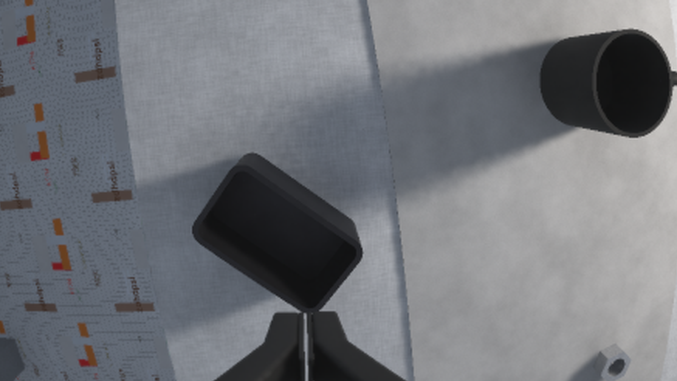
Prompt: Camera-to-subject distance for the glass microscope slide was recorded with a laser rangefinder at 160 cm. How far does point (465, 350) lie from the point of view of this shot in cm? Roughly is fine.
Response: 40

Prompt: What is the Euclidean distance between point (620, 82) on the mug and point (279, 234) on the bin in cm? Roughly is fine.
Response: 30

